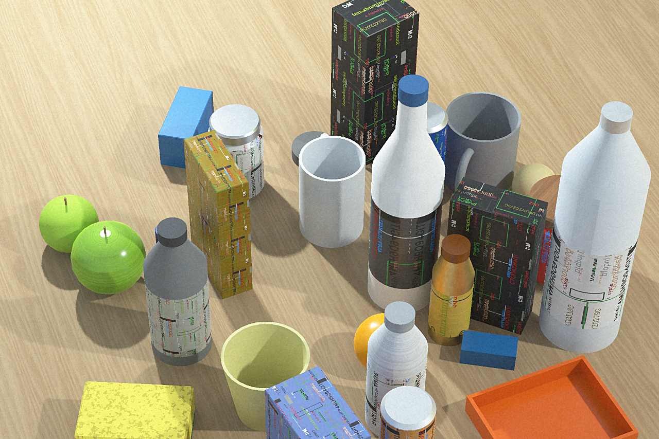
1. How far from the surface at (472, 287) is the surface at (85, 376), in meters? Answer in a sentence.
The distance is about 0.42m.
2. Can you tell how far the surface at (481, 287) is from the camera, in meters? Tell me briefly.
About 1.74m.
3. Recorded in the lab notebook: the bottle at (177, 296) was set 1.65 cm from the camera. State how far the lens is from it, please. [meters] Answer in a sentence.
That 1.65 cm doesn't fit this picture. I'd estimate 1.65m.
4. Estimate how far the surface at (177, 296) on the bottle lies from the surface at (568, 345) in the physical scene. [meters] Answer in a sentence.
I'd say 0.43m.
